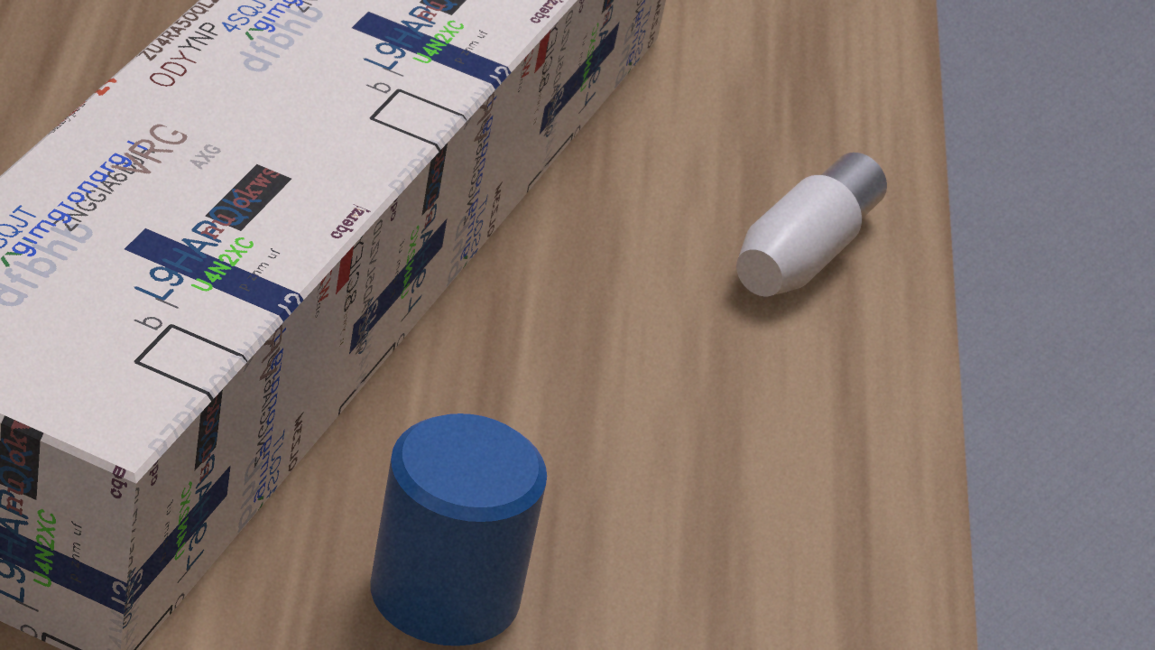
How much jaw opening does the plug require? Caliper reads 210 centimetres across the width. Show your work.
210 centimetres can't be right, so I'll go by the picture.
Depth: about 49.0 cm
Edge pixels: (784, 196), (838, 253)
Size in pixels = sqrt((838 - 784)^2 + (253 - 196)^2) = 79 px
Focal length: about 2900 px
Physical size = depth * size in pixels / focal length = 49.0 * 79 / 2900 = 1.3 cm
